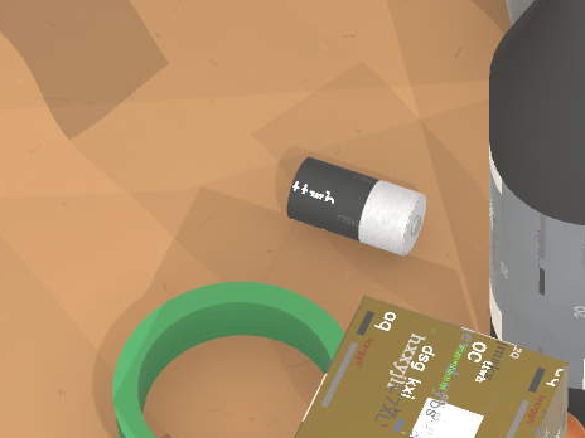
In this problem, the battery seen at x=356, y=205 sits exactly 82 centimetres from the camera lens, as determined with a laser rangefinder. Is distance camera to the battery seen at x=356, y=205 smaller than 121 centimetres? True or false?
True.
